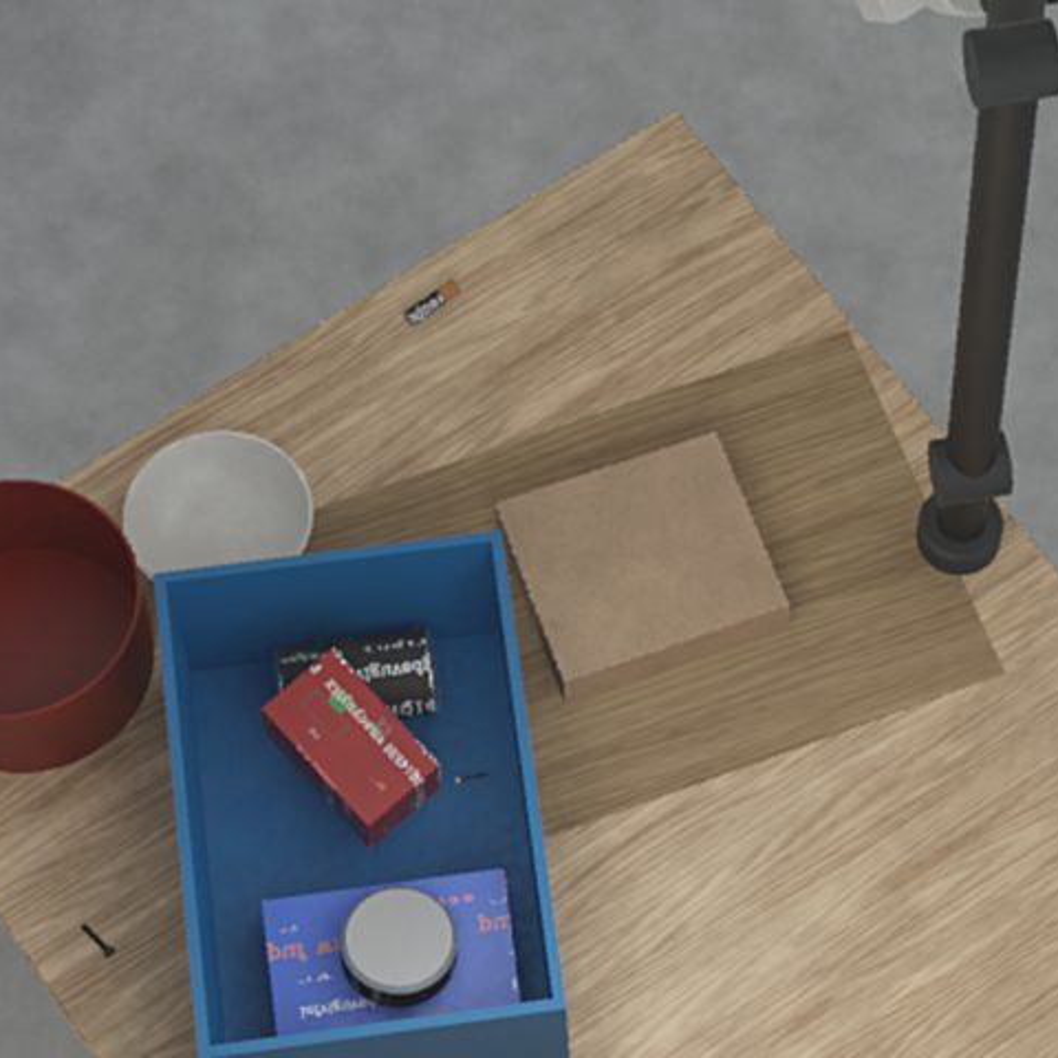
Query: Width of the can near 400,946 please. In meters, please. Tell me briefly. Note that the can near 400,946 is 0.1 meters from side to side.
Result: 0.1 meters, going by the figure you gave.
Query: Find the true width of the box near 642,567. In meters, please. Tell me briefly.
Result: 0.22 meters
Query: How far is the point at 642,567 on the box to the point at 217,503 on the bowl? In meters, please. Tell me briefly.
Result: Straight line: 0.42 meters.
